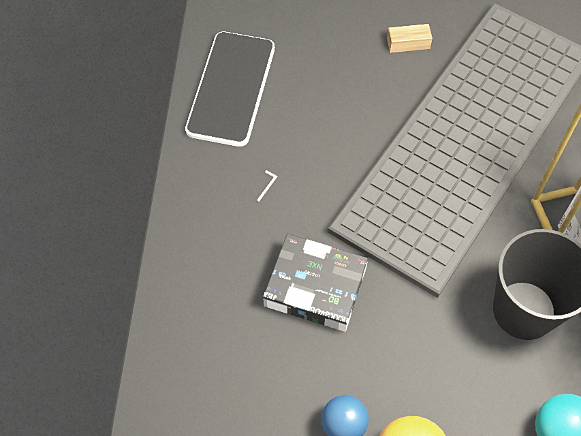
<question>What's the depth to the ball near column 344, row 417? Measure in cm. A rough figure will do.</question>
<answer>roughly 77 cm</answer>
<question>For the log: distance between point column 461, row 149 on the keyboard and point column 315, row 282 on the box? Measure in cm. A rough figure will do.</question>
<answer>roughly 22 cm</answer>
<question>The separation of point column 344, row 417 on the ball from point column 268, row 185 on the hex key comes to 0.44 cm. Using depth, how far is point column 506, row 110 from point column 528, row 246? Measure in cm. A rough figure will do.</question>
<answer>roughly 20 cm</answer>
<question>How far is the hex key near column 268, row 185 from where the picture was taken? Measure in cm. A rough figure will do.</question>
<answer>roughly 93 cm</answer>
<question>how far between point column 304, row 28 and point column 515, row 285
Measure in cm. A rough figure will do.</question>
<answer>roughly 39 cm</answer>
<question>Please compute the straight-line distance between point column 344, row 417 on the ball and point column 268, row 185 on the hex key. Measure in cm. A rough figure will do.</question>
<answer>About 27 cm, going by the photo. Is 0.44 cm a typo?</answer>
